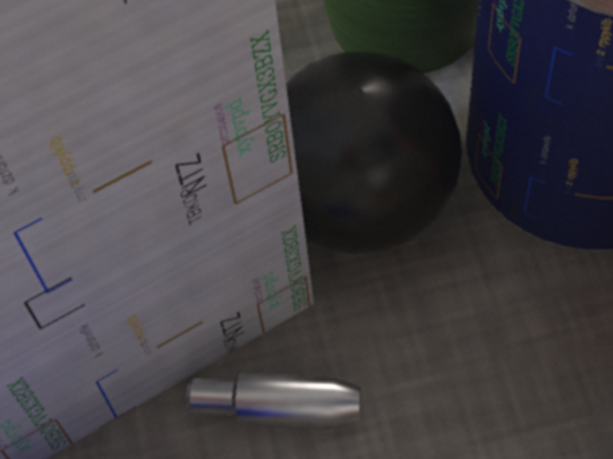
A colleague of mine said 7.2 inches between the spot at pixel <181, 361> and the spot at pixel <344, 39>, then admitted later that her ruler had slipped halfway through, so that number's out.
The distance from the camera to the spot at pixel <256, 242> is 11.9 inches.
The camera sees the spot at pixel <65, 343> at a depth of 11.3 inches.
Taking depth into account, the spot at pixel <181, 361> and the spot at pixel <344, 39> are 4.8 inches apart.
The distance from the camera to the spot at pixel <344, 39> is 15.2 inches.
